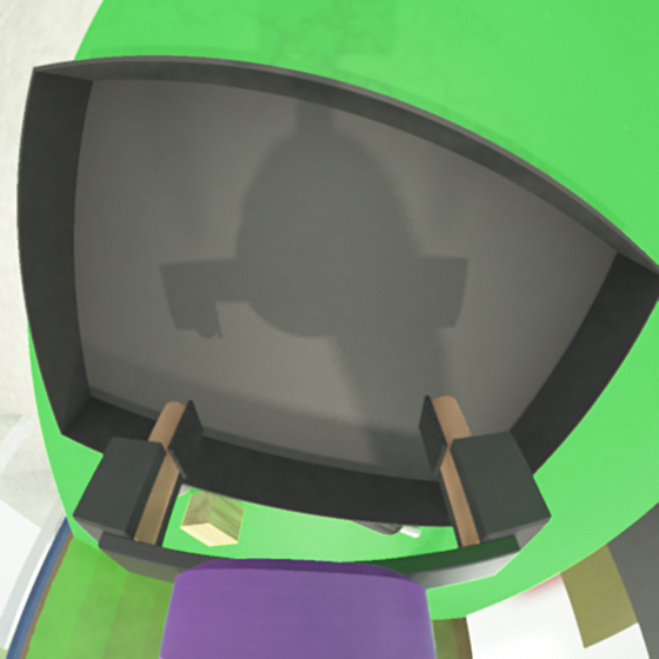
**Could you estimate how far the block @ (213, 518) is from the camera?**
About 220 mm.

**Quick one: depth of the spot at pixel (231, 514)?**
About 240 mm.

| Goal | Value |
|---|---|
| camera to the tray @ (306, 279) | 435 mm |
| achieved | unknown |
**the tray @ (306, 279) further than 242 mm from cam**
No.

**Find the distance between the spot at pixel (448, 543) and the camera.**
About 303 mm.

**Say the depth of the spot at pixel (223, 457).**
About 198 mm.

